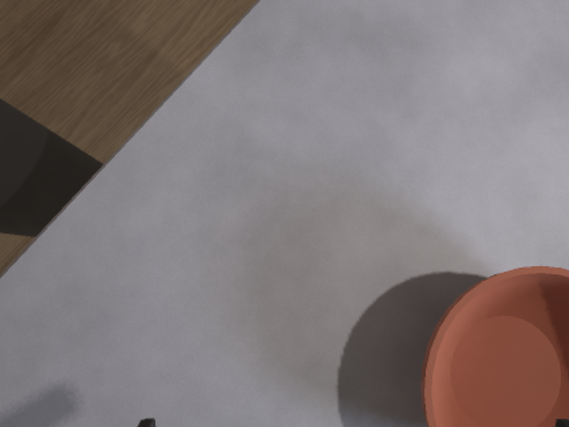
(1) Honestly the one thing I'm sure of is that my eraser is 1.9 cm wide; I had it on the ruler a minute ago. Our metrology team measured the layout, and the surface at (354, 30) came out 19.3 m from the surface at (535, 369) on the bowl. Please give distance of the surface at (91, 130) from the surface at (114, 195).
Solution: around 92.9 cm
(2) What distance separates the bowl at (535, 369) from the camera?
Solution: around 23.2 cm
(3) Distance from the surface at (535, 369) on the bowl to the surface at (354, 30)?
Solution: It looks closer to 19.3 cm, so I'd double-check that 19.3 m.
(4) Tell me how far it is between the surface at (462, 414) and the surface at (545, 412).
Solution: around 4.1 cm
